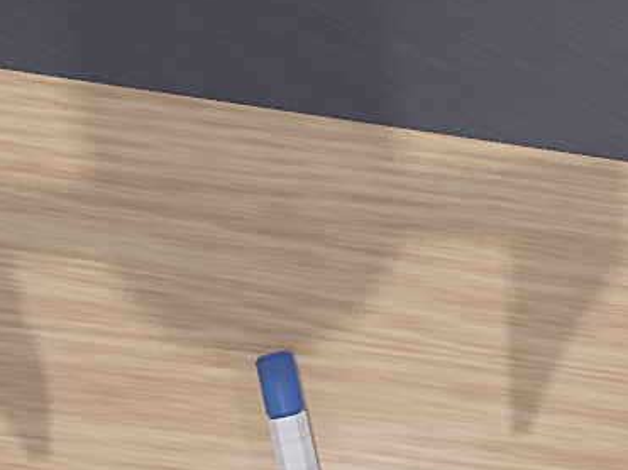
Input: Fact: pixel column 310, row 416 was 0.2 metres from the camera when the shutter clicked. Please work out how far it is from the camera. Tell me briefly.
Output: The range from the camera to pixel column 310, row 416 is 0.2 metres.
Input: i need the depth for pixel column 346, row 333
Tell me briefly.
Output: The distance between the lens and pixel column 346, row 333 is 0.201 metres.
